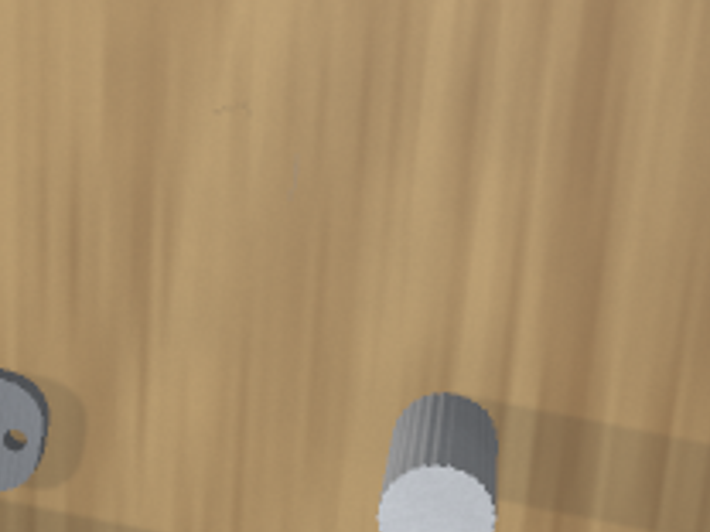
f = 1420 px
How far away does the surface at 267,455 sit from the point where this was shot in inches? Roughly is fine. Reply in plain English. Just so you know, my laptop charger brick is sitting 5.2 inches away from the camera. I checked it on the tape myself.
Depth: 10 inches.
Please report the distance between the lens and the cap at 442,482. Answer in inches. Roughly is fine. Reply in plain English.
It's about 9 inches away.
